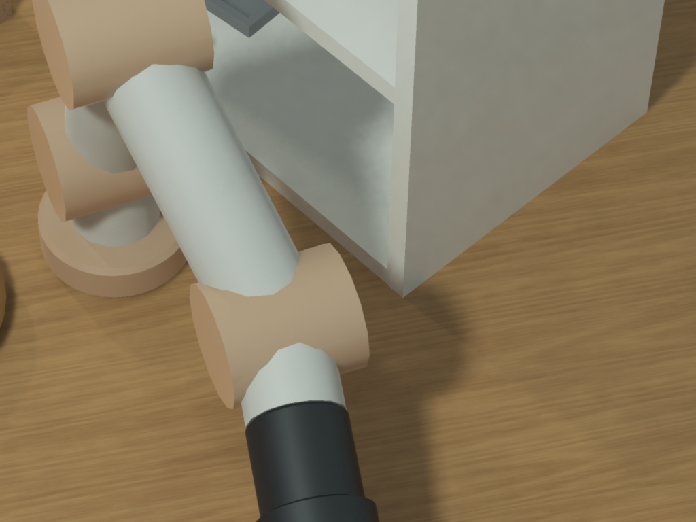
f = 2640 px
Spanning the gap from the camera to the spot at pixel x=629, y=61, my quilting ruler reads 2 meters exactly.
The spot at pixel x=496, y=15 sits 1.8 meters from the camera.
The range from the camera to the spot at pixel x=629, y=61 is 2 meters.
